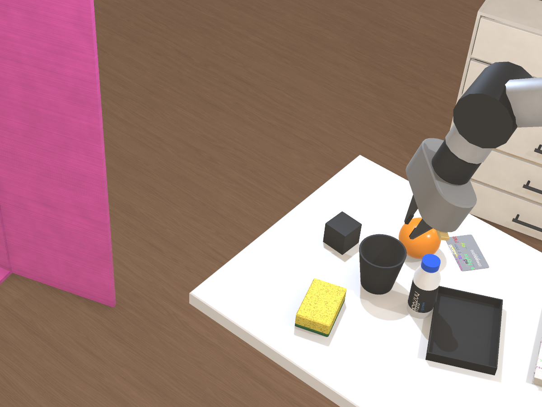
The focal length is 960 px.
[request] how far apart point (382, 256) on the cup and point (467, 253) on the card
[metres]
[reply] 0.175
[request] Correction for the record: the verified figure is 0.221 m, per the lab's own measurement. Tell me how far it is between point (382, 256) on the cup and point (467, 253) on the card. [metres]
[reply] 0.221
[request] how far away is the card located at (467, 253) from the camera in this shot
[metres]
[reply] 2.18
